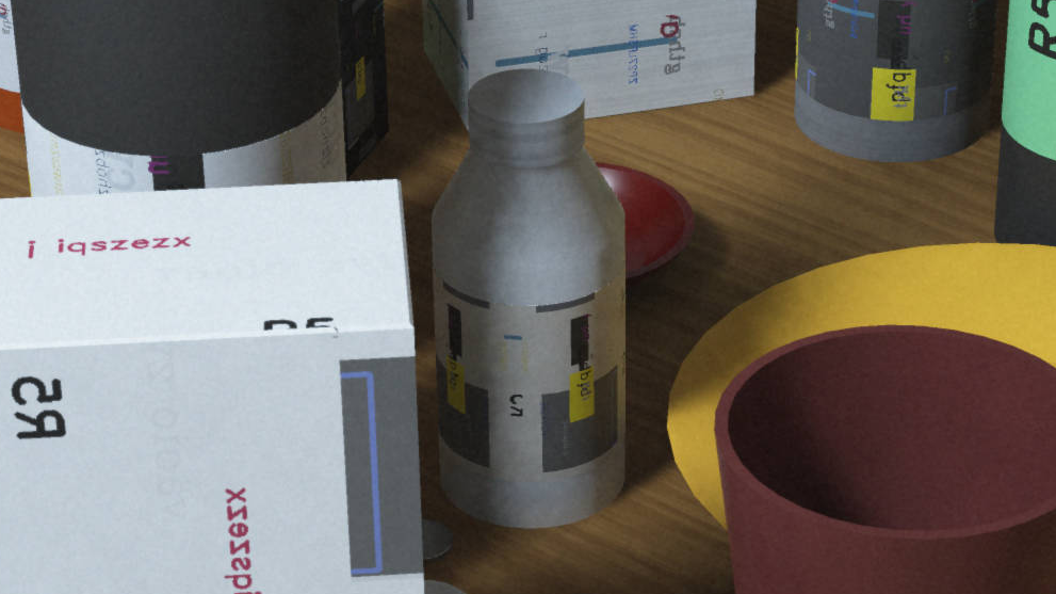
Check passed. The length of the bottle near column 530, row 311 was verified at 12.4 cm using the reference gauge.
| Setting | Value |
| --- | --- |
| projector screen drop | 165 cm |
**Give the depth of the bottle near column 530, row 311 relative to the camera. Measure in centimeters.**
85.9 cm.

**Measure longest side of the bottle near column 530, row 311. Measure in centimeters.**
12.4 cm end to end.

